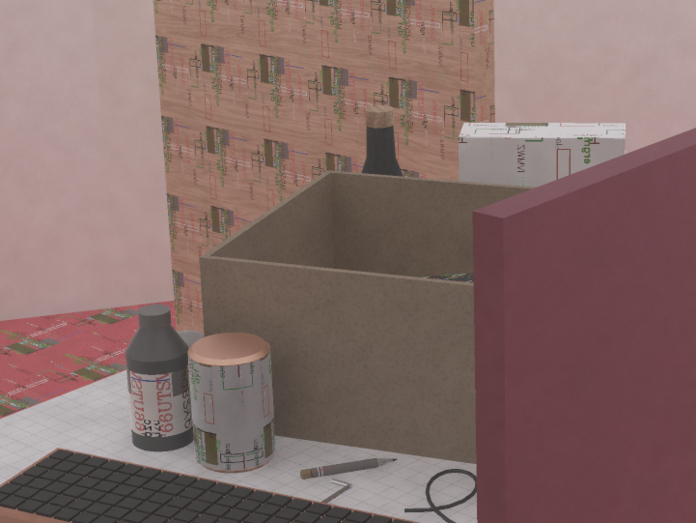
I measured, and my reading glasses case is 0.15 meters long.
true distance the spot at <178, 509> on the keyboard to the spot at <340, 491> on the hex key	0.15 meters
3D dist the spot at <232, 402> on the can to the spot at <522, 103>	2.94 meters
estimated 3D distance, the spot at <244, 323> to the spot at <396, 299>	0.16 meters
